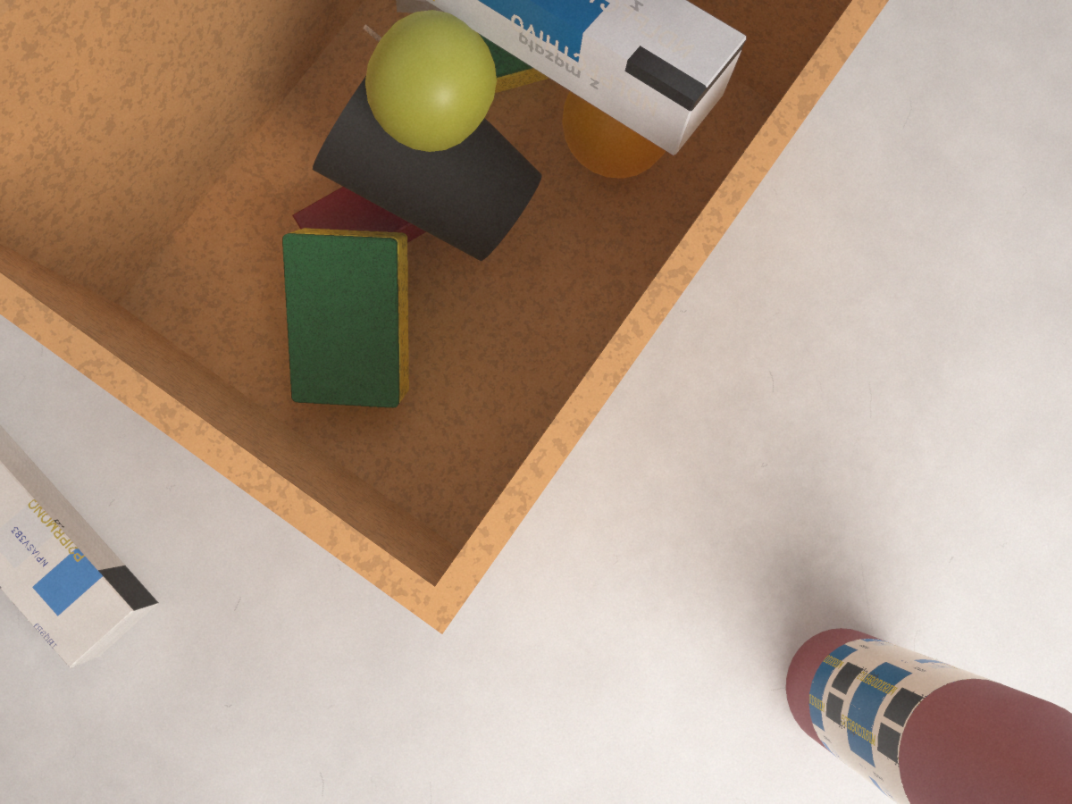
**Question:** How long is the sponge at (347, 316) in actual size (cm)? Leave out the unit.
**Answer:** 10.5

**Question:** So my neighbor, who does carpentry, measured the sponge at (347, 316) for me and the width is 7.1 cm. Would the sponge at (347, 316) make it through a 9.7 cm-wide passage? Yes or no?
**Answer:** yes

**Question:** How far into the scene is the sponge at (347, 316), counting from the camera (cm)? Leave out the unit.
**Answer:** 48.4

